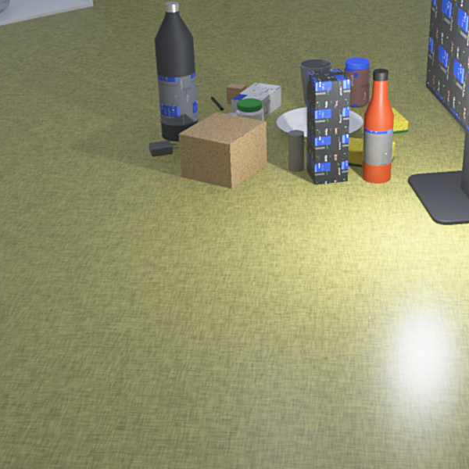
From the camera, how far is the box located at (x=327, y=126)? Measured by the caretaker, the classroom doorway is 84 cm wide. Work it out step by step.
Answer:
True size ~ 8.8 cm
Opposite edges: (306, 127), (349, 127)
Size in pixels = 349 - 306 = 43 px
Focal length ~ 920 px
Distance from the camera = focal length * true size / size in pixels = 920 * 8.8 / 43 = 188.3 cm
